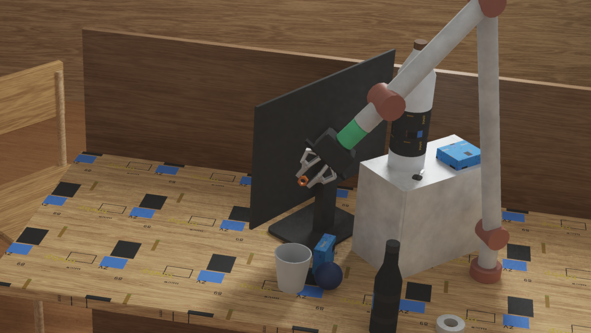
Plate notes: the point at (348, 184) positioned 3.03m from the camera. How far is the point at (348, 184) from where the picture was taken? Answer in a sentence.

You said it's 3.03m.

